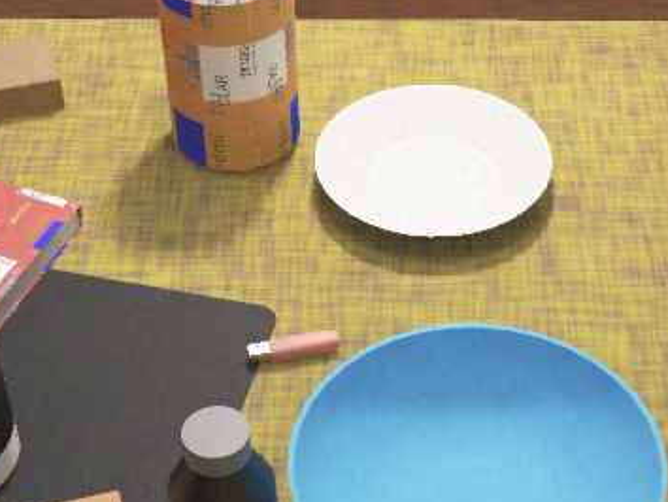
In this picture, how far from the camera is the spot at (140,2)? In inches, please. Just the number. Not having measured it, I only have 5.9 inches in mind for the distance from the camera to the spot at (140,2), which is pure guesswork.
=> 97.9
